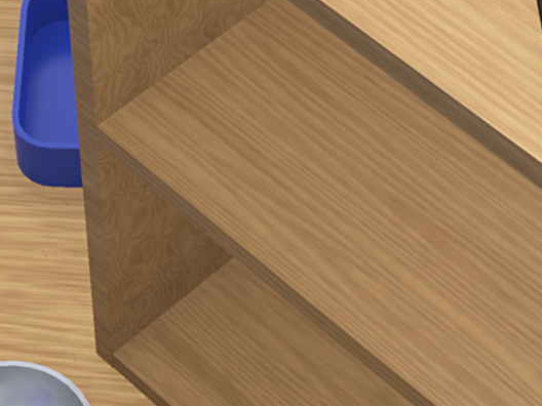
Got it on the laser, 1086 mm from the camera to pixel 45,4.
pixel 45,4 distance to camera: 1086 mm.
